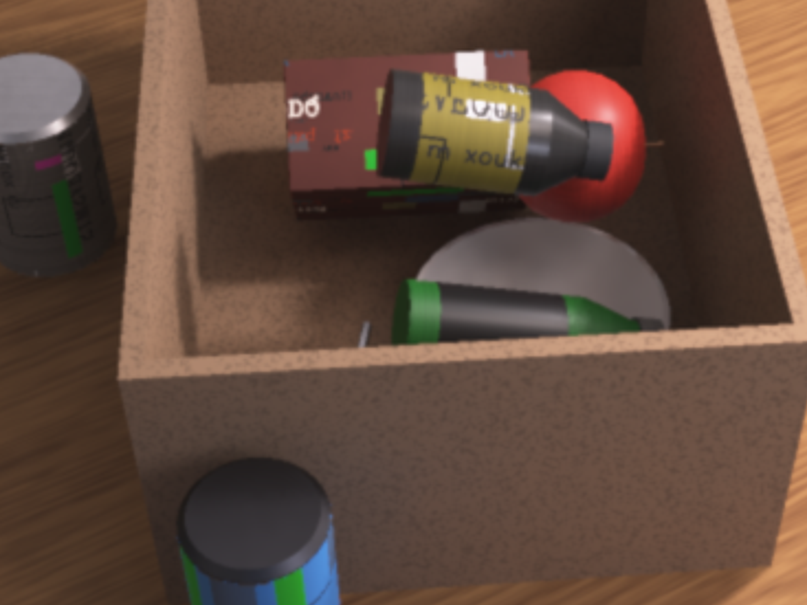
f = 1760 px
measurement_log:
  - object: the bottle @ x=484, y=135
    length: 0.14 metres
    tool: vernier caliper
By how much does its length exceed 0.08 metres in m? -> 0.06
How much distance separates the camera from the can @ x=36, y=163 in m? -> 1.126
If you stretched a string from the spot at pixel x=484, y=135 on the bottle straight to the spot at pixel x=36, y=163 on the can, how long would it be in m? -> 0.309
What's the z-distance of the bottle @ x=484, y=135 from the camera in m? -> 1.015
